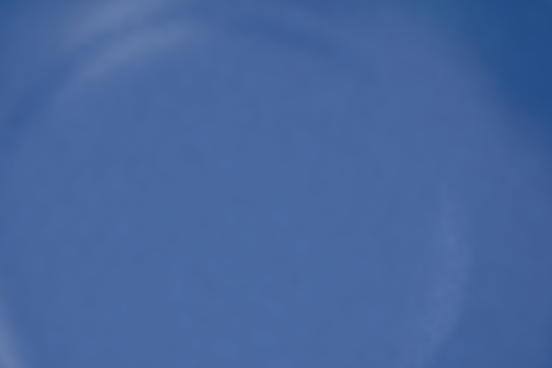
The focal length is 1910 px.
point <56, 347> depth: 42.6 centimeters
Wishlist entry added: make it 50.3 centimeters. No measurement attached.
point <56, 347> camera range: 42.6 centimeters
